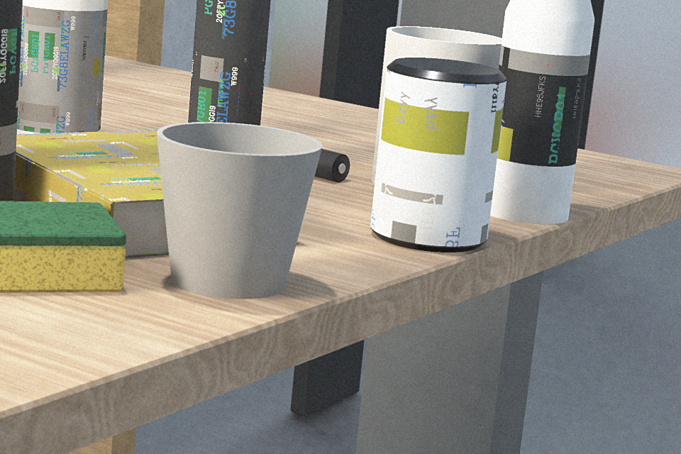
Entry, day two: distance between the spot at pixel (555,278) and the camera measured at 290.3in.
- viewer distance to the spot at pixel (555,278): 290.3in
